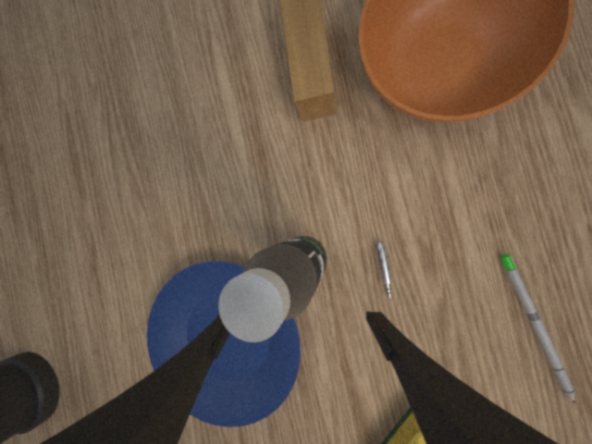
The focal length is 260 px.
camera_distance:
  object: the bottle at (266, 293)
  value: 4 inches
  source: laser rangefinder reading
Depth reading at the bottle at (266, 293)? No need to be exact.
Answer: That's given as 4 inches.
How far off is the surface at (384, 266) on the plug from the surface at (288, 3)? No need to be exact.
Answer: 8 inches
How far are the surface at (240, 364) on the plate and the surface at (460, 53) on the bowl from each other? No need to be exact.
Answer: 13 inches
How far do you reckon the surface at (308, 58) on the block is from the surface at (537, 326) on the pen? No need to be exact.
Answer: Straight line: 10 inches.
